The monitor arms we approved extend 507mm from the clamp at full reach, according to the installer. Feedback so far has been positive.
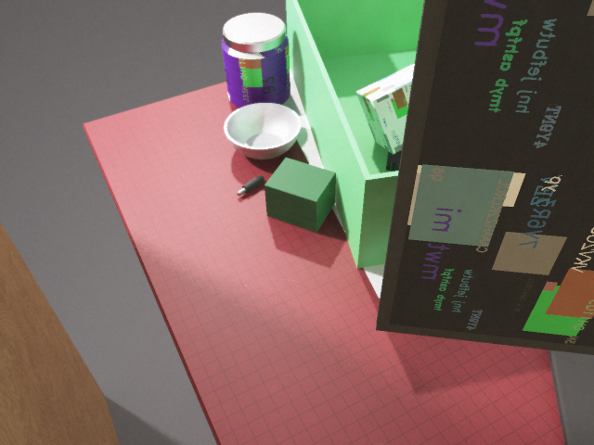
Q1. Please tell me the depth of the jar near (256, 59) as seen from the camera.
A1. 681mm

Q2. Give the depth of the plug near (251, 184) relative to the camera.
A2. 632mm

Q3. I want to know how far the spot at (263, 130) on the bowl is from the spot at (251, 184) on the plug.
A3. 106mm

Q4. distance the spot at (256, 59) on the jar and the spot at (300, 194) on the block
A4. 214mm

